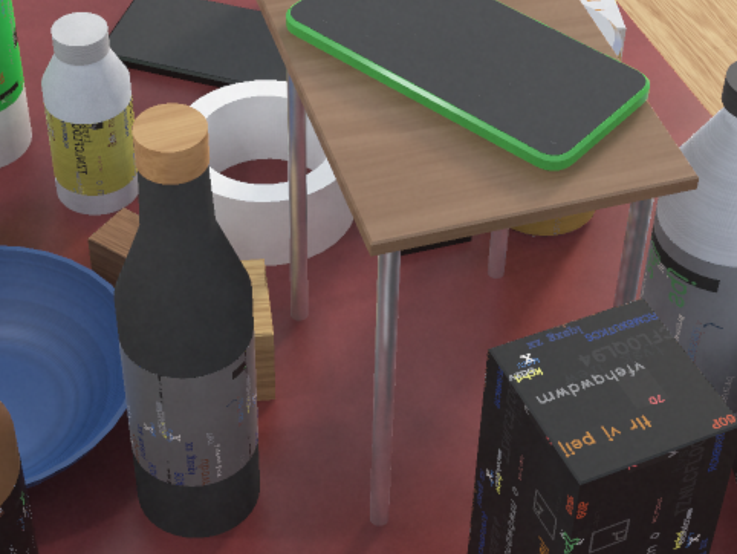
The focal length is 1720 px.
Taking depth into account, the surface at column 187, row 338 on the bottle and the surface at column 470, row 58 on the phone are 17.1 centimetres apart.
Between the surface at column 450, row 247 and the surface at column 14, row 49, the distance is 27.1 centimetres.
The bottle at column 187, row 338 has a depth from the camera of 72.8 centimetres.
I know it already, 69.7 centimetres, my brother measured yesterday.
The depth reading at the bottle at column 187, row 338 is 69.7 centimetres.
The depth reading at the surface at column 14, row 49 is 93.3 centimetres.
